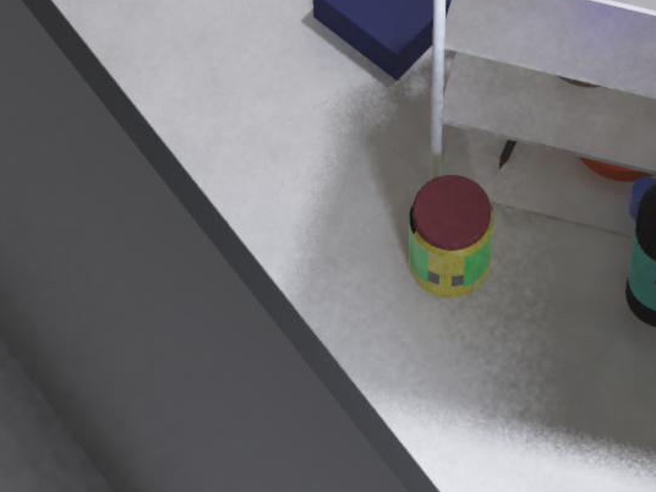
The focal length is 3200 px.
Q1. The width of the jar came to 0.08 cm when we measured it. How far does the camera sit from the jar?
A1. 3.07 m

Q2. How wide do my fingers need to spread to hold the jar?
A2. That 0.08 cm doesn't fit this picture. I'd estimate 0.08 m.

